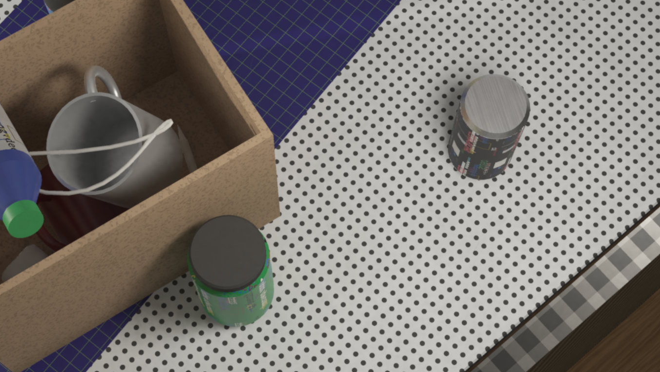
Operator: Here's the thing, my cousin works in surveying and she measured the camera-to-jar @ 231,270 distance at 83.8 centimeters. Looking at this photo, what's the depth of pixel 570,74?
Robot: Depth: 101 centimeters.
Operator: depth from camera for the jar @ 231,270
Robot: 83.8 centimeters, going by the figure you gave.
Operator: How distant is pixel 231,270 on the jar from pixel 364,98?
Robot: 22.9 centimeters
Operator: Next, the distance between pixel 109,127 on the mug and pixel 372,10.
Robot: It comes to 25.5 centimeters.
